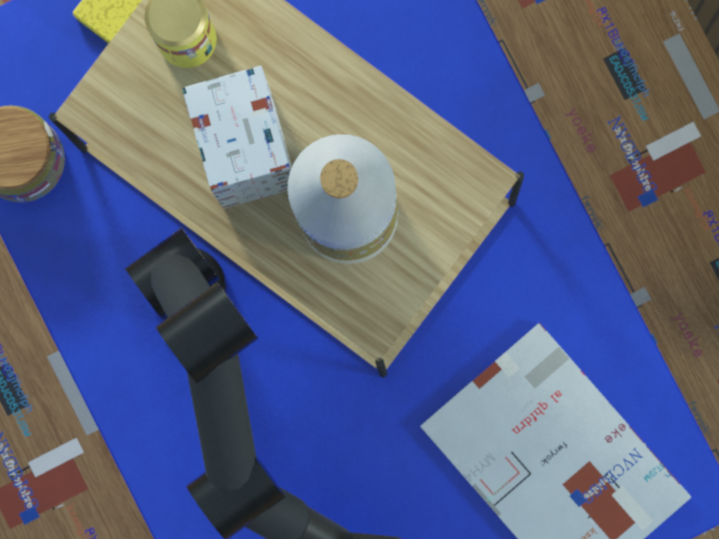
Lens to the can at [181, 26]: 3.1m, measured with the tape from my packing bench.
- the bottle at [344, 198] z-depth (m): 2.89
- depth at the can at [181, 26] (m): 3.1
